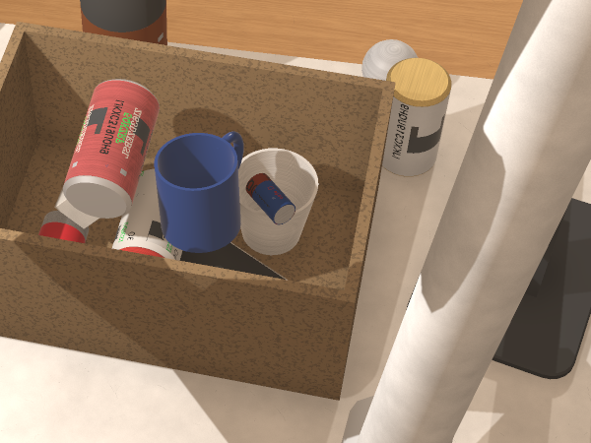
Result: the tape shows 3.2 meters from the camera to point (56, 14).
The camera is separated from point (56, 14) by 3.2 meters.
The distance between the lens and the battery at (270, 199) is 1.7 meters.
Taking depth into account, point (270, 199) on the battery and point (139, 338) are 0.2 meters apart.
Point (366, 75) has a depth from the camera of 1.9 meters.
